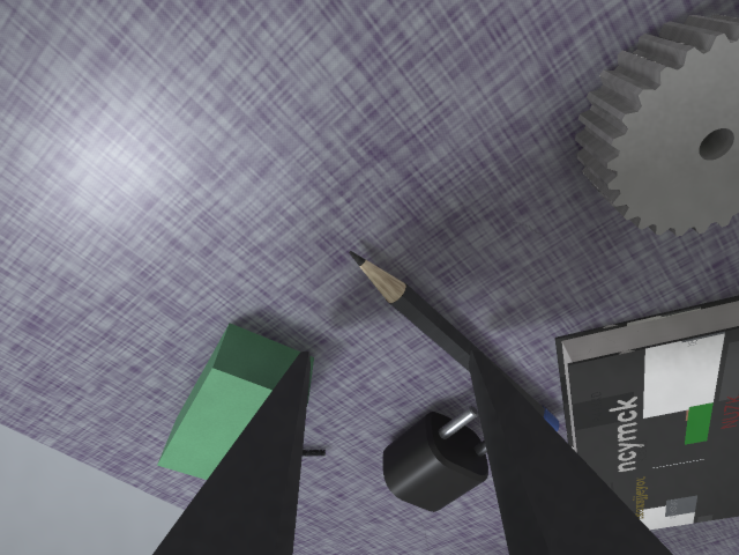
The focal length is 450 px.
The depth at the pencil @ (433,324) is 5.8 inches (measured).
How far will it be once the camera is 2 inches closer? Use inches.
That comes to 3.8 inches.
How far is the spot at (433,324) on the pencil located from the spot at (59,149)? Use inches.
I get 4.6 inches.
